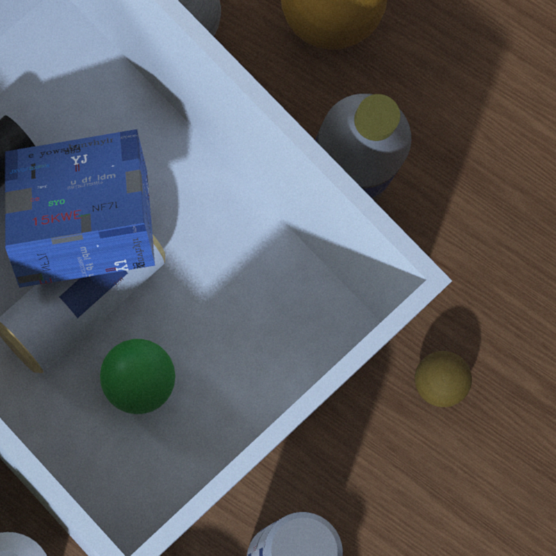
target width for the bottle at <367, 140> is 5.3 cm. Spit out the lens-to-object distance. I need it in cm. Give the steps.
True span ≈ 6.4 cm
Opposite edges: (337, 103), (400, 167)
Span in pixels = √((400 − 337)² + (167 − 103)²) = 90 px
Focal length ≈ 1650 px
Depth = focal length × true span ÷ span in pixels = 1650 × 6.4 ÷ 90 = 117.3 cm
